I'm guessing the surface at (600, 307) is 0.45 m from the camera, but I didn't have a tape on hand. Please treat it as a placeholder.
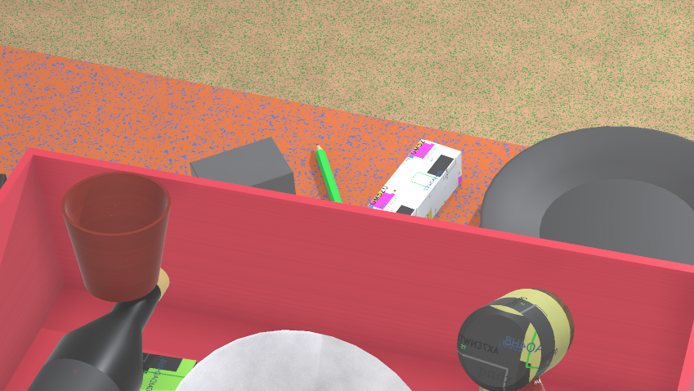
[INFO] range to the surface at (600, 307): 1.41 m
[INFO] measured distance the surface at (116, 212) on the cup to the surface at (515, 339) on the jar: 0.38 m
